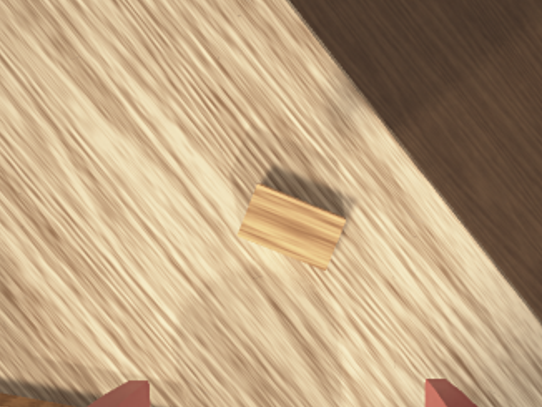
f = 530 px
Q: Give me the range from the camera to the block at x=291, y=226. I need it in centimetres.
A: 28.8 centimetres.
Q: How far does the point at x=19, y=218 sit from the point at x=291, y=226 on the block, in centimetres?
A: 15.7 centimetres.
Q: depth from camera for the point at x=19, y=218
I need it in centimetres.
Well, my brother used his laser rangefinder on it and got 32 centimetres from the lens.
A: 32 centimetres.
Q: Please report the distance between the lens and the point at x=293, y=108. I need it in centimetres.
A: 30.1 centimetres.
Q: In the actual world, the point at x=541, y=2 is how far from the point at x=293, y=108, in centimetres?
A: 105.1 centimetres.
